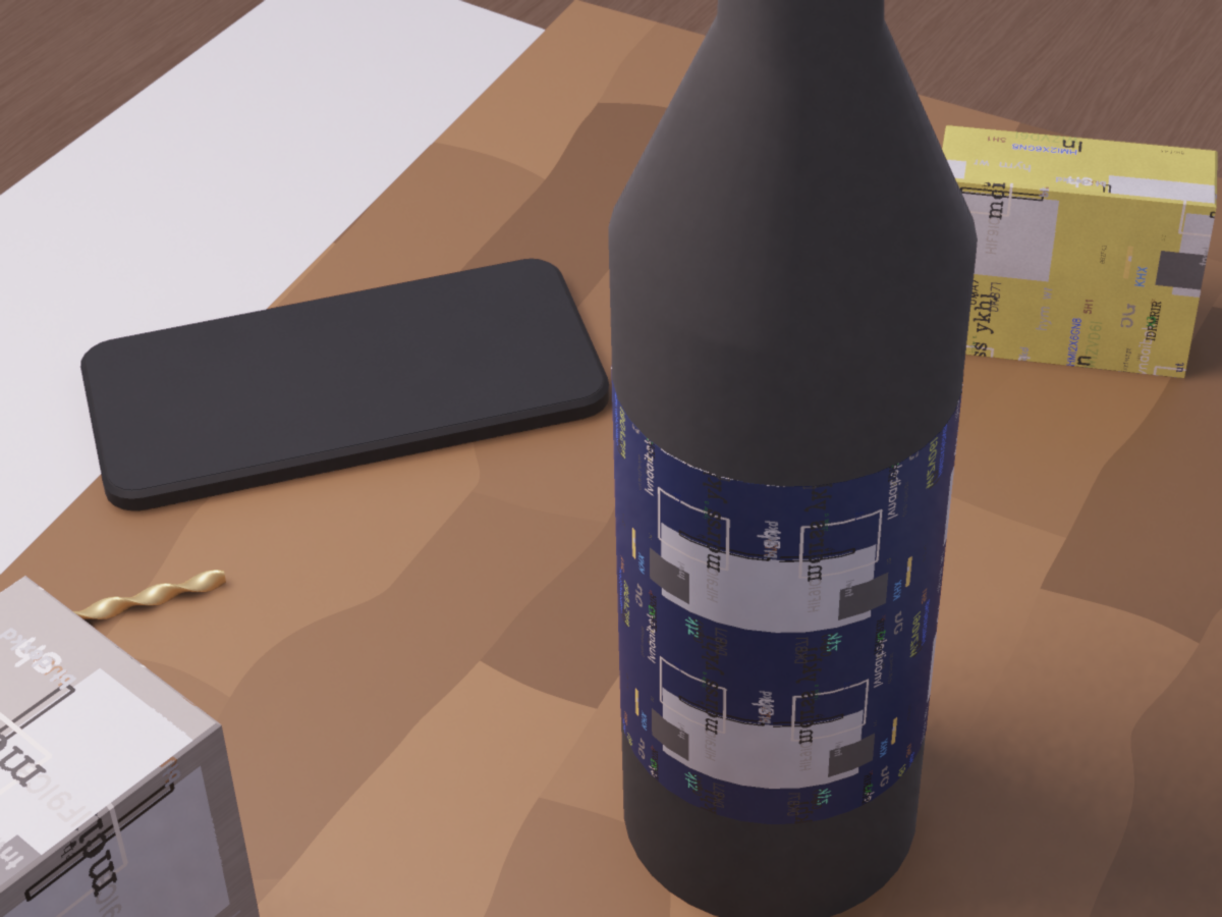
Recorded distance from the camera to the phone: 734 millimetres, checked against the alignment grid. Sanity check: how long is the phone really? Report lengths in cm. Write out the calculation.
Distance ≈ 73.4 cm (given)
Edge pixels: (93, 431), (586, 332)
Span in the image = √((586 − 93)² + (431 − 332)²) = 503 px
Focal length ≈ 2390 px
Real span = distance × span in the image ÷ focal length = 73.4 × 503 ÷ 2390 = 15.4 cm
